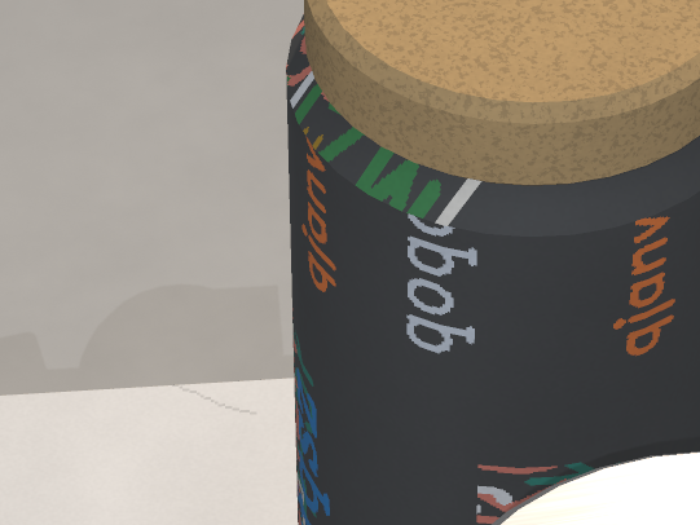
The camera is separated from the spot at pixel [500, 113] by 457mm.
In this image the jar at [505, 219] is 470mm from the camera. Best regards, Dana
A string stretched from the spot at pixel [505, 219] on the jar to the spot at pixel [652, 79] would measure 28mm.
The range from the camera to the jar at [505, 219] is 470mm.
